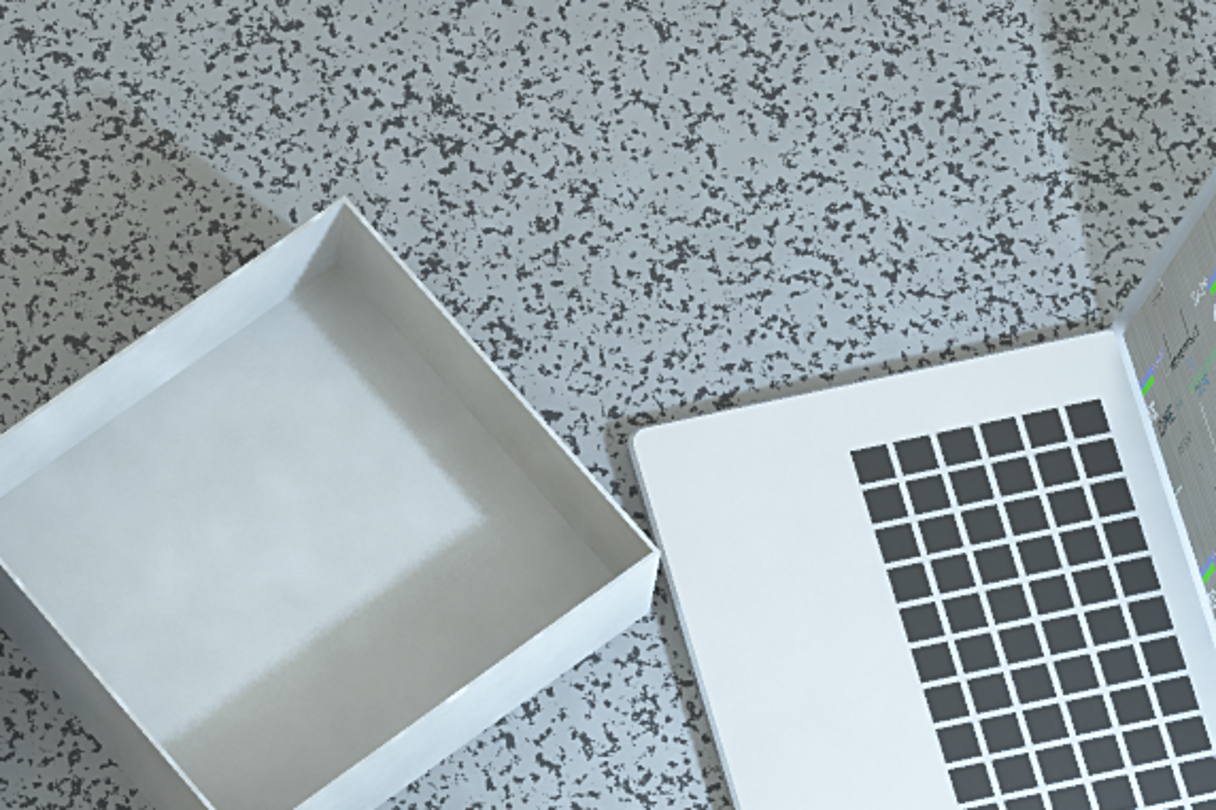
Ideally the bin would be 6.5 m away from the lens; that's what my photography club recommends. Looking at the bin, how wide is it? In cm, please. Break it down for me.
Distance from the camera ~ 381.3 cm
Edges: (68, 706), (514, 386)
Apparent size = sqrt((514 - 68)**2 + (706 - 386)**2) = 549 px
Focal length ~ 9030 px
Real size = distance from the camera * apparent size / focal length = 381.3 * 549 / 9030 = 23.2 cm
